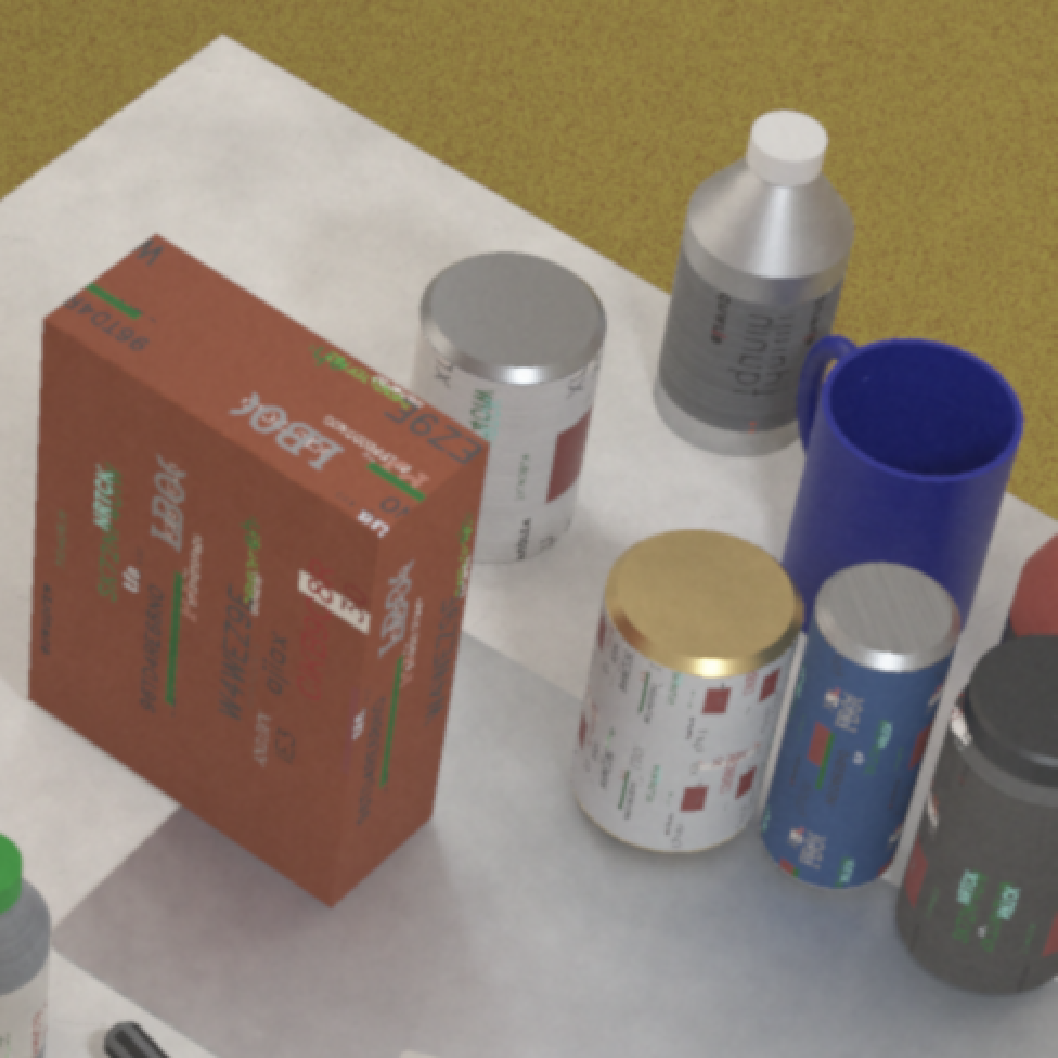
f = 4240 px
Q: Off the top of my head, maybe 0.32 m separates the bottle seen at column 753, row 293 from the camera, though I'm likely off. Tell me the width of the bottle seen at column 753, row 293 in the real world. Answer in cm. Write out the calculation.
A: Distance from the camera ≈ 171.7 cm
Opposite edges: (677, 265), (838, 302)
Span in pixels = √((838 - 677)² + (302 - 265)²) = 165 px
Physical span = distance from the camera · span in pixels / focal length = 171.7 · 165 / 4240 = 6.7 cm
